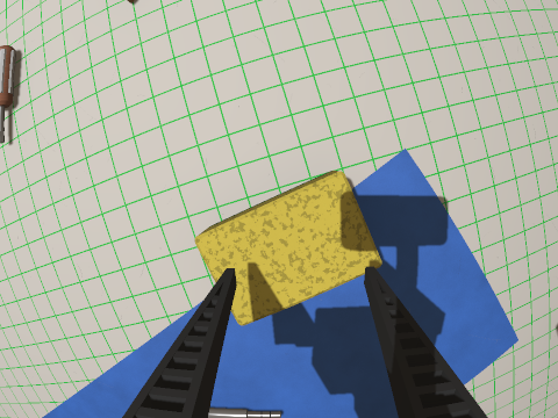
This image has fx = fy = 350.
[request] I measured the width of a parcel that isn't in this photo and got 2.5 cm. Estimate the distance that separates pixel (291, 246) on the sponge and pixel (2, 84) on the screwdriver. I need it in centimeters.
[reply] 28.2 cm
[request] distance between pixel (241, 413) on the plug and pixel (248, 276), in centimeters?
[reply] 14.2 cm
